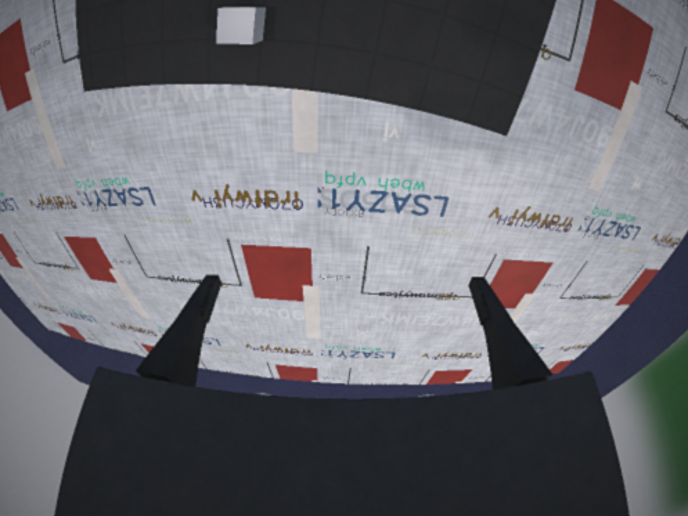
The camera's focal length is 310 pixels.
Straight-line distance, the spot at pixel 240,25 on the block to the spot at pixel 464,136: 0.253 meters.
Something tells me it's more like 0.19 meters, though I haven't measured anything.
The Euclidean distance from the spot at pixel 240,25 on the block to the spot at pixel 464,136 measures 0.253 meters.
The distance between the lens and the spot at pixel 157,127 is 0.302 meters.
